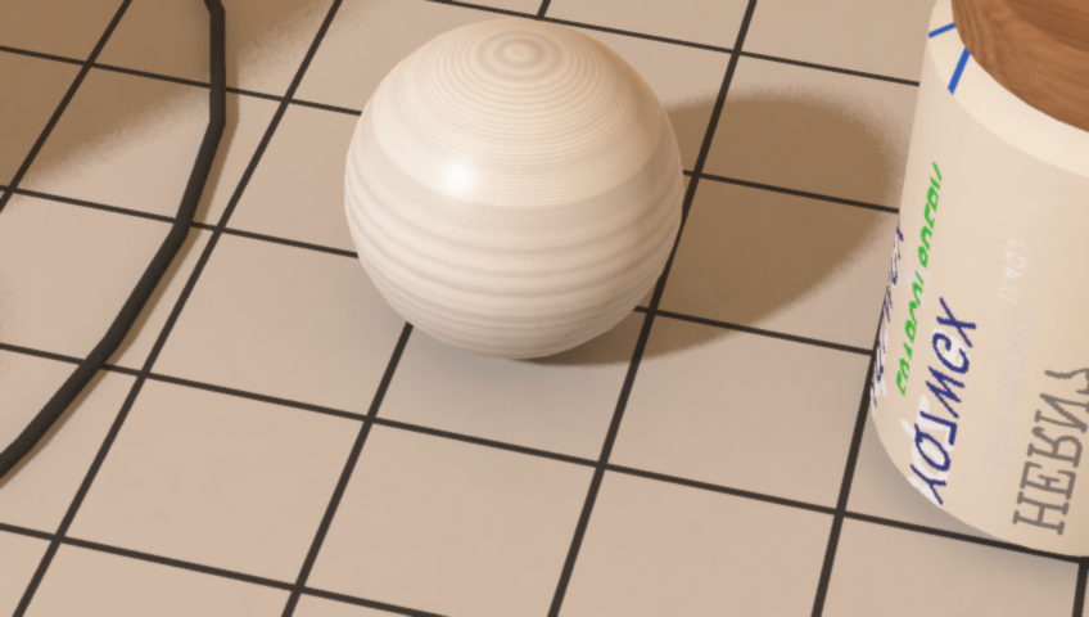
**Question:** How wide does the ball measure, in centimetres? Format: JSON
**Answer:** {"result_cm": 6.5}

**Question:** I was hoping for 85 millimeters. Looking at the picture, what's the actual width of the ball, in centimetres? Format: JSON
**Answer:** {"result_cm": 6.5}

